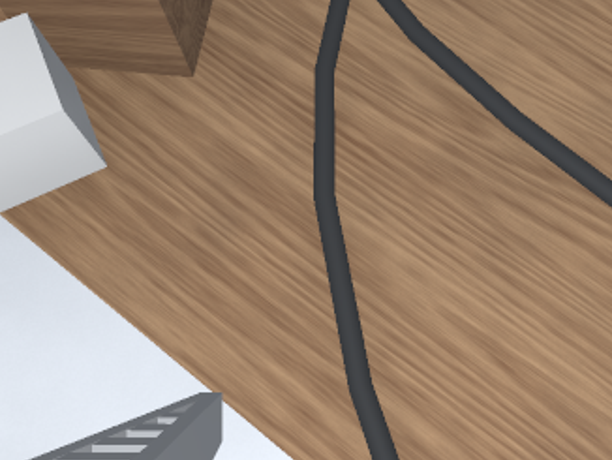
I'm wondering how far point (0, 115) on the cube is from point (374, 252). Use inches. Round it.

Around 5 inches.

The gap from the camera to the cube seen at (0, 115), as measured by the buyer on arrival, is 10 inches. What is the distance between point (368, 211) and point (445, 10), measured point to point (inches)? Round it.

Around 3 inches.

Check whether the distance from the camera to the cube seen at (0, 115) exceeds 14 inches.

No.

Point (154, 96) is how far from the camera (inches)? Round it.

Around 12 inches.

